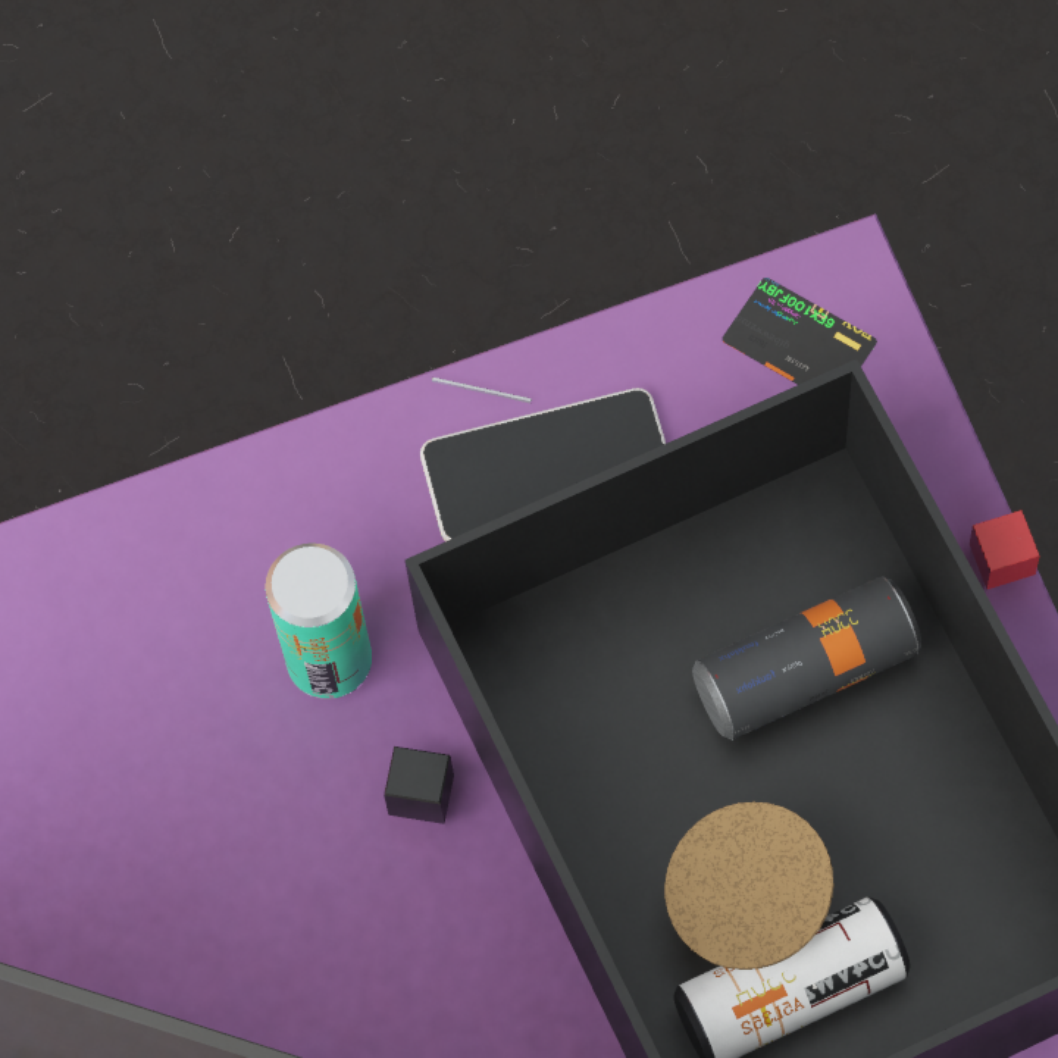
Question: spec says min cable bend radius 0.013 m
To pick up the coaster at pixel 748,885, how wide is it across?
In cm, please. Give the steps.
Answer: Depth ≈ 230.0 cm
Opposite edges: (666, 886), (832, 886)
Span in pixels = 832 - 666 = 166 px
Focal length ≈ 3900 px
Real span = depth * span in pixels / focal length = 230.0 * 166 / 3900 = 9.8 cm
